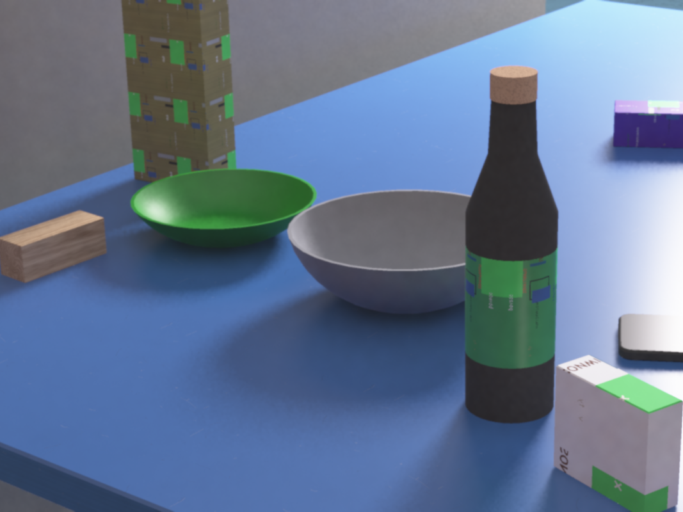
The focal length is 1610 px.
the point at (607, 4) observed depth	2255 millimeters
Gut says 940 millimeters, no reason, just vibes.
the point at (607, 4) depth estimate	2255 millimeters
